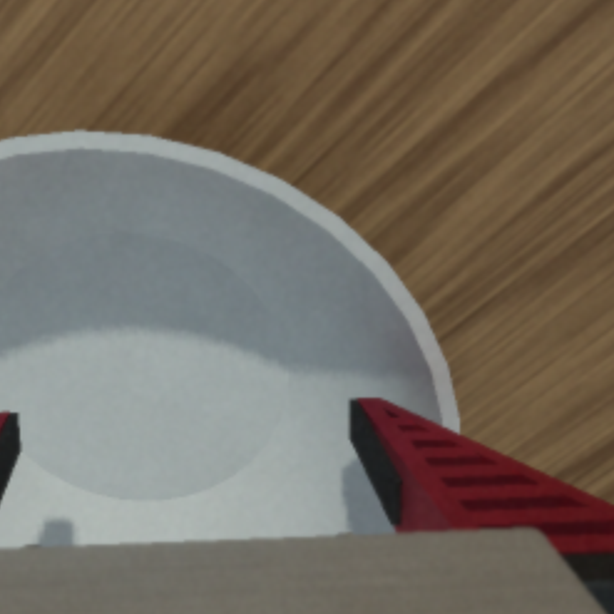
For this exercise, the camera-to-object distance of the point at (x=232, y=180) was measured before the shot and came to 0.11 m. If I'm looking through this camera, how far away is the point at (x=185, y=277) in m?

0.141 m

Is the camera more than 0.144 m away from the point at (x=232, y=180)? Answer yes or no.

no

